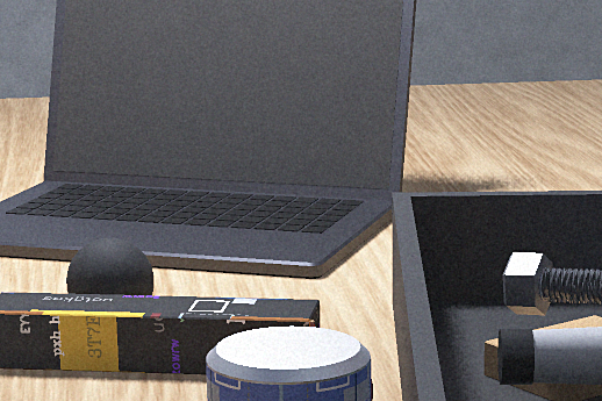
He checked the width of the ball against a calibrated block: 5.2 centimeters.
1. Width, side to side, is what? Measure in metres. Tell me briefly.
0.052 metres
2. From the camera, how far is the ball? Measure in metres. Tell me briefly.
It's 1.172 metres away.
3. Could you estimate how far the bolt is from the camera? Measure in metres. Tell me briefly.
The camera is 1.028 metres from the bolt.
